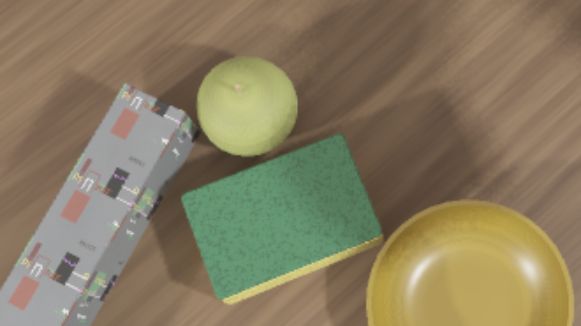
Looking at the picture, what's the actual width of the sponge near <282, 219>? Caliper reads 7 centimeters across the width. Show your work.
Physical size ≈ 7.0 cm (from the question)
No estimate is needed, so the answer is 7.0 cm.
